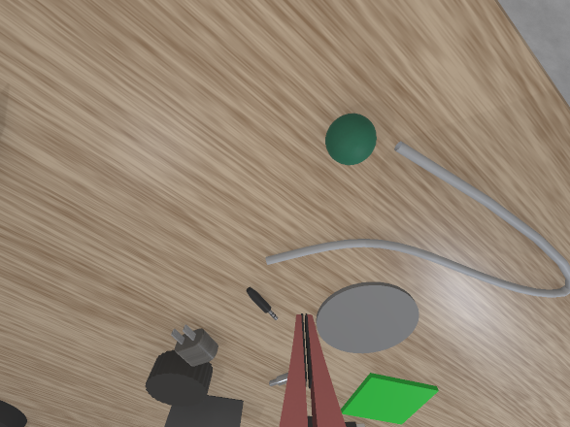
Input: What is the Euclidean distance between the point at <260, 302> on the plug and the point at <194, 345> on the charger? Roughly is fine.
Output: 0.07 meters
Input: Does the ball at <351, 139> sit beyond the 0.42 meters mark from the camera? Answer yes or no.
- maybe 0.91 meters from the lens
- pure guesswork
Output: no
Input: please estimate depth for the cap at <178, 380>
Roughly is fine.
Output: 0.25 meters
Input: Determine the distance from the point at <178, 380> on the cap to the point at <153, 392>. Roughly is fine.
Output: 0.03 meters
